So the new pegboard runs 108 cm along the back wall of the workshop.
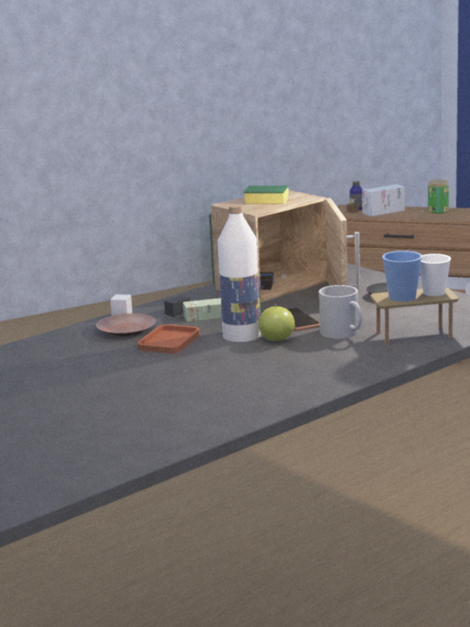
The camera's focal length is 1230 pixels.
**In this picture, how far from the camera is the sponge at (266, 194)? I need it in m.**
3.14

